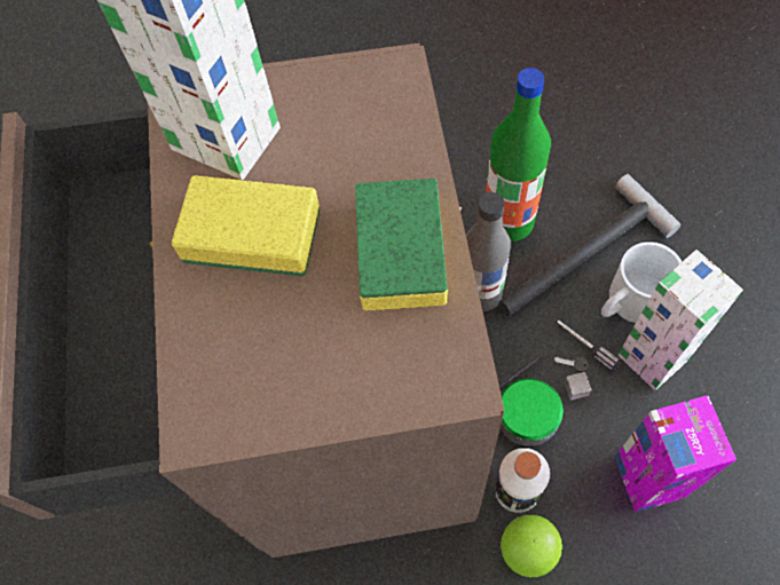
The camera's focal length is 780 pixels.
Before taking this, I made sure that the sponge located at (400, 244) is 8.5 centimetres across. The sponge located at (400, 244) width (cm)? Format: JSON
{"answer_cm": 8.5}
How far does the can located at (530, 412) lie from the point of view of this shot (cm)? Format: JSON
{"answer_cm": 127.9}
